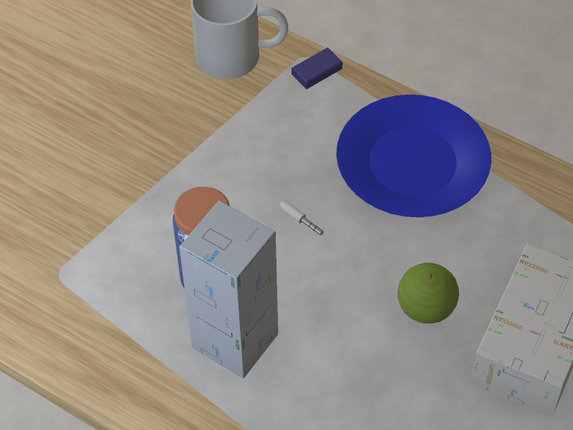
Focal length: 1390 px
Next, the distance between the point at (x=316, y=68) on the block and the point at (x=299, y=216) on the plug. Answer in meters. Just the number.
0.22
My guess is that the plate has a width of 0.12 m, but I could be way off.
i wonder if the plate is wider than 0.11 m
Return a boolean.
true
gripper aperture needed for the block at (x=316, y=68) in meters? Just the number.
0.03
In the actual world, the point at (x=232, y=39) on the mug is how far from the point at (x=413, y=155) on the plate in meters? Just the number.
0.26
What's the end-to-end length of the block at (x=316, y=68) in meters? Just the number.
0.06
